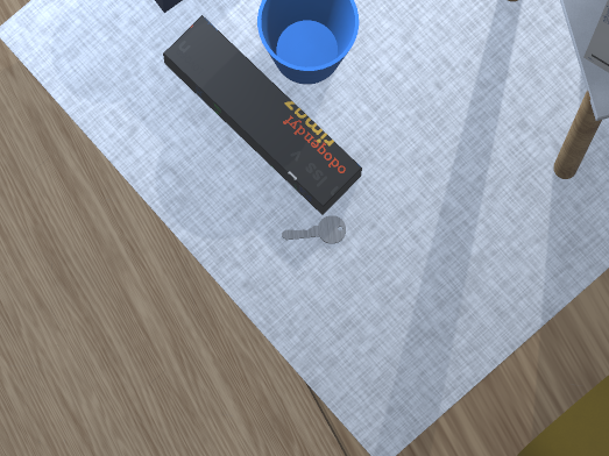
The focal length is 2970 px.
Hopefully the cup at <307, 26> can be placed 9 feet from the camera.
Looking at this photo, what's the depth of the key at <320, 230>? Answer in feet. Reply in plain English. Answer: Somewhere near 7.9 feet.
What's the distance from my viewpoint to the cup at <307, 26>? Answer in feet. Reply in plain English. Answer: 8 feet from the camera.
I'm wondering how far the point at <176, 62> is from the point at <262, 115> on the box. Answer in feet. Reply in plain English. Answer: Around 0.3 feet.
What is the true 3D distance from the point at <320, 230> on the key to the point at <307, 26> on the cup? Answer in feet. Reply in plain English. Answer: Just about 0.6 feet.
